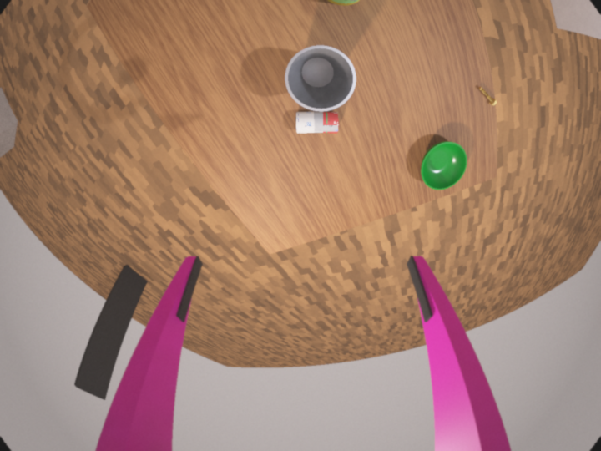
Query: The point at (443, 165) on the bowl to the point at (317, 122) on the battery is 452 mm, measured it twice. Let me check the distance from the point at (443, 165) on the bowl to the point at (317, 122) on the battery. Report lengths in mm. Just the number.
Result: 452
